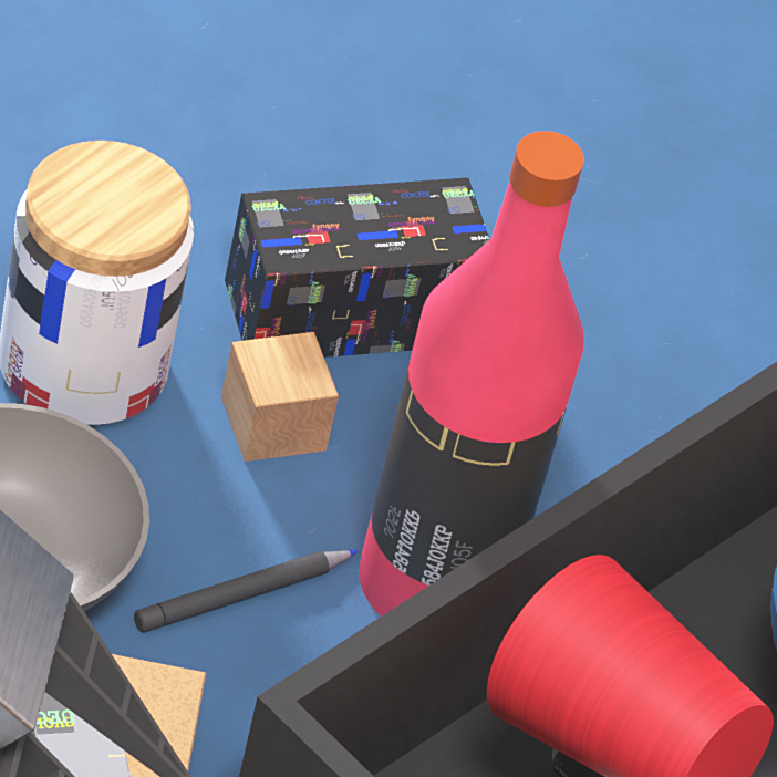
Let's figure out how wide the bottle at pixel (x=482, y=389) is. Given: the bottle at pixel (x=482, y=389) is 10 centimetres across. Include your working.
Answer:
Actual span = 10.0 cm (from the question)
Answer: 10.0 cm
